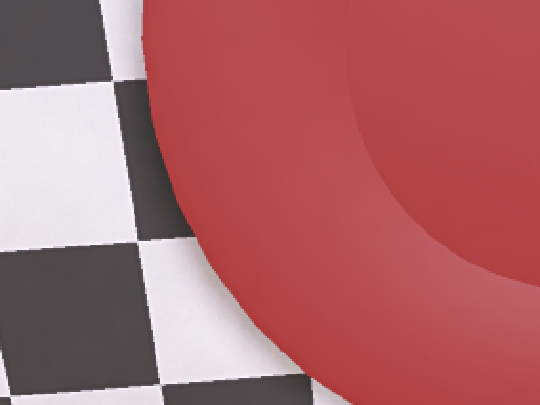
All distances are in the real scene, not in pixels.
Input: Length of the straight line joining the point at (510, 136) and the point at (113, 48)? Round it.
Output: The distance is about 4 inches.
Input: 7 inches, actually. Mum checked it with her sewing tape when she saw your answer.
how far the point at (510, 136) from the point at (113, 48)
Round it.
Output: 7 inches
